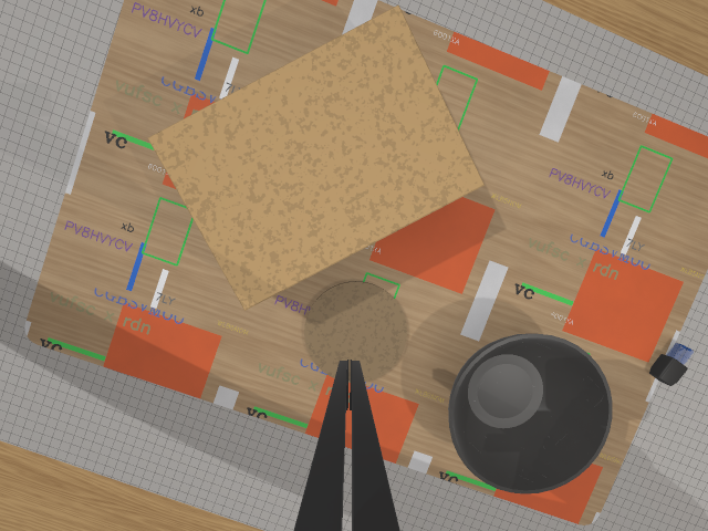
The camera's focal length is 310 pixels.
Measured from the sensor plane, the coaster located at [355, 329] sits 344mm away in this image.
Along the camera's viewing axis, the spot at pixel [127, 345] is 343mm out.
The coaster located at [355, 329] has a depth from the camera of 344mm.
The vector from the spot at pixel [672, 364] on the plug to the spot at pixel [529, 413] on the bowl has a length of 167mm.
